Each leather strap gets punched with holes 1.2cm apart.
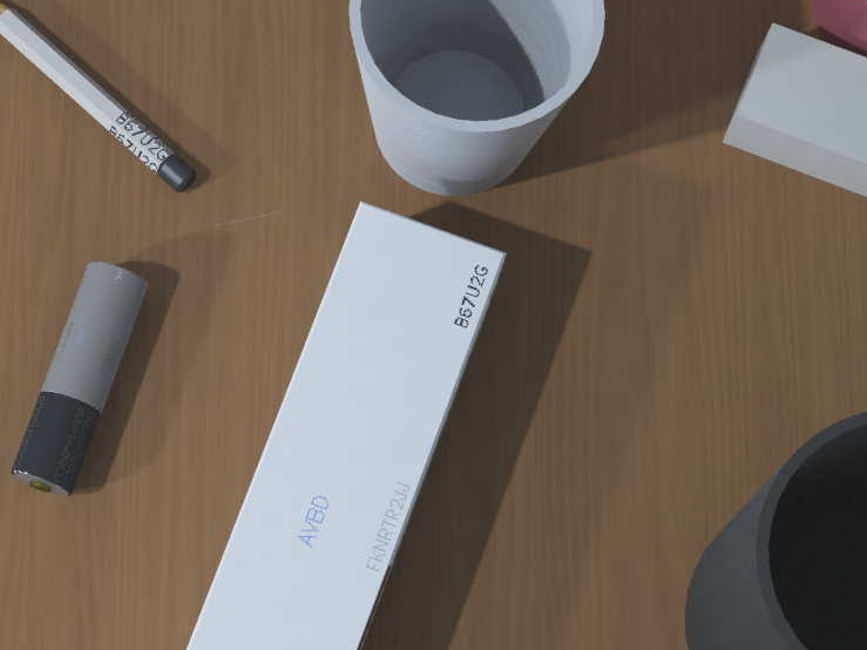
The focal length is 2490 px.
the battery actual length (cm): 7
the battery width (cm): 2
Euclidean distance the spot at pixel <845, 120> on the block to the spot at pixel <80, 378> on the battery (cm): 23
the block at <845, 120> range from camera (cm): 71
